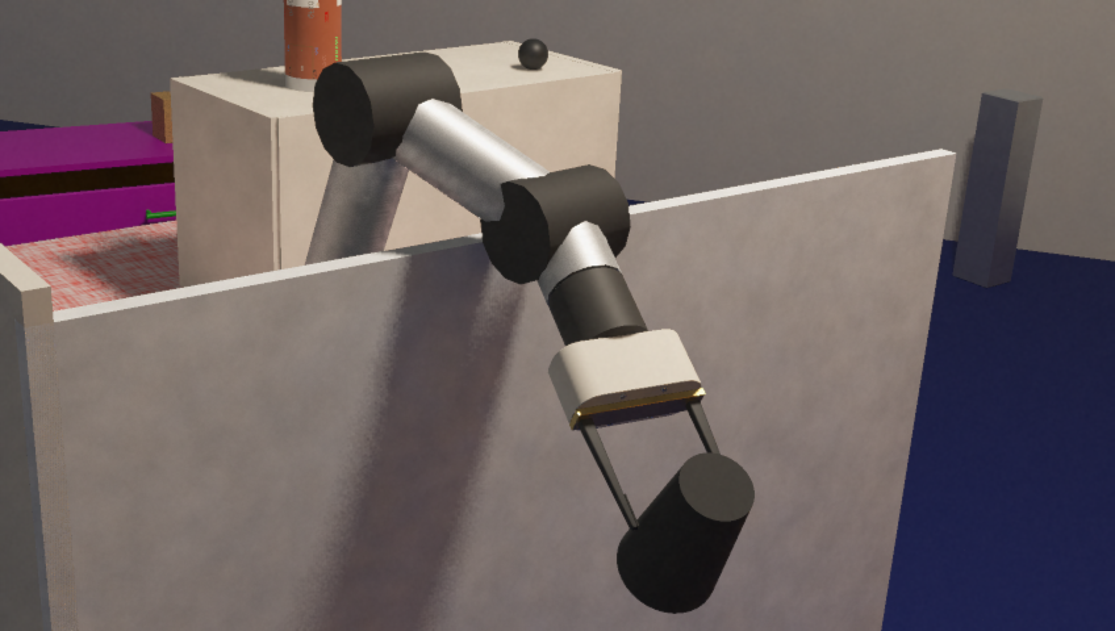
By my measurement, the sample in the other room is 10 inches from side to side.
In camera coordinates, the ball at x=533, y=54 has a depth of 71.8 inches.
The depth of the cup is 37.8 inches.
